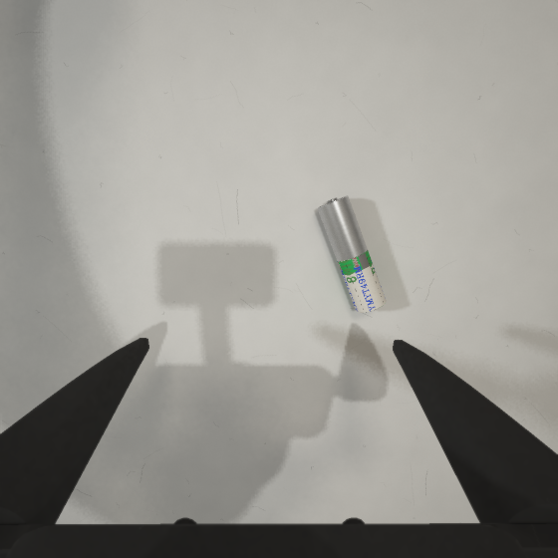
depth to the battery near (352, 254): 20 centimeters.
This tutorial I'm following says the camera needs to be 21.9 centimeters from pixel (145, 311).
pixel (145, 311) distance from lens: 22.2 centimeters.
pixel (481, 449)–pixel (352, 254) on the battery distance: 11.9 centimeters.
